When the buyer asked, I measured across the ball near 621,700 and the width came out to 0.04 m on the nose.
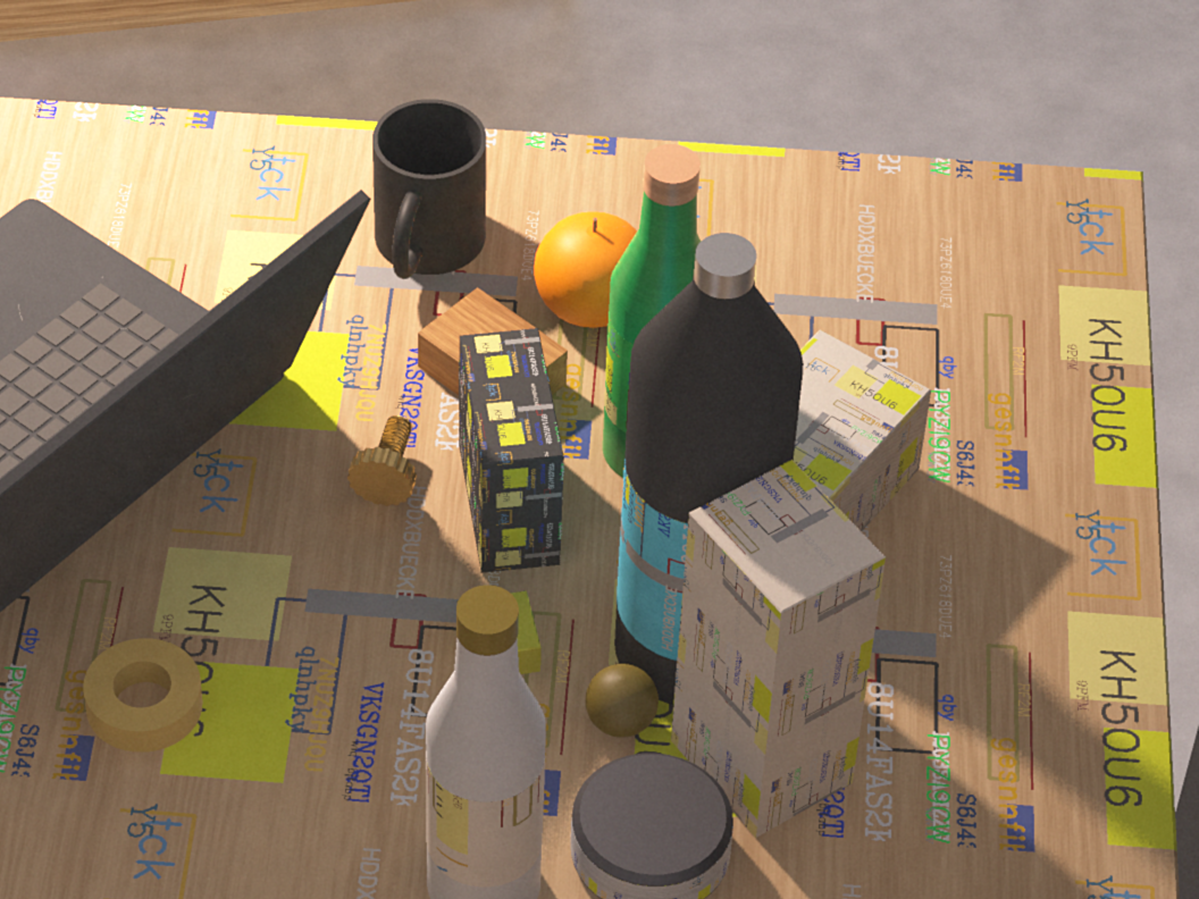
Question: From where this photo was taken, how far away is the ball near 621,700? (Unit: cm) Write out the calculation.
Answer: Real size = 4.0 cm (from the question)
Edge pixels: (596, 675), (646, 725)
Size in pixels = sqrt((646 - 596)**2 + (725 - 675)**2) = 71 px
Focal length ~ 3560 px
Depth = focal length * real size / size in pixels = 3560 * 4.0 / 71 = 200.6 cm
